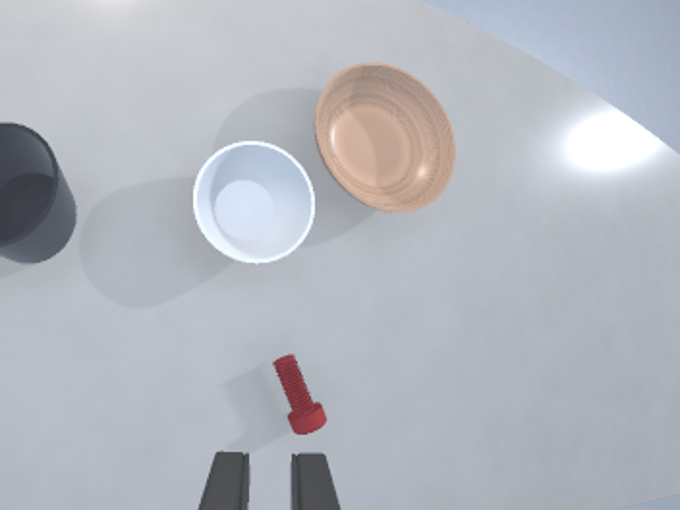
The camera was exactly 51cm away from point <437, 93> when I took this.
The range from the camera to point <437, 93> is 51cm.
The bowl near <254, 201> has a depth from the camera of 41cm.
